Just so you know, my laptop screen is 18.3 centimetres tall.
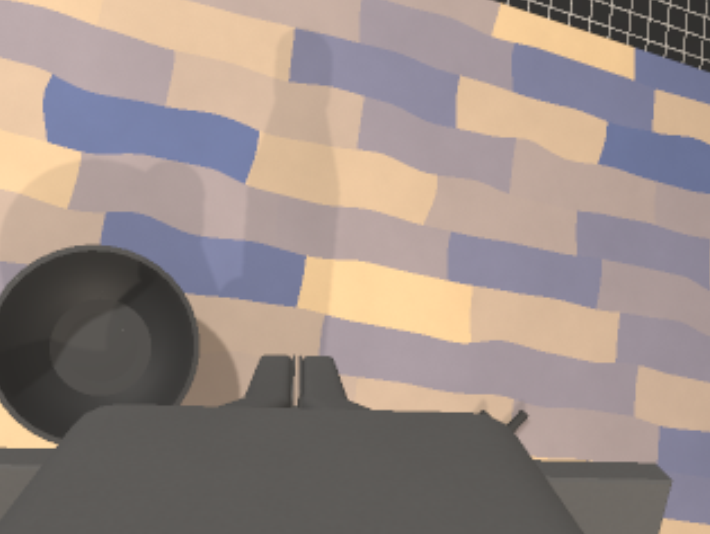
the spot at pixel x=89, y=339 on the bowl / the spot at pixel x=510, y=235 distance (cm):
28.2
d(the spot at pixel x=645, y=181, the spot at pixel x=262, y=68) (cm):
29.2
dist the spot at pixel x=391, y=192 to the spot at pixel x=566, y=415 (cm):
19.6
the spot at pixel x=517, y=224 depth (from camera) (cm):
43
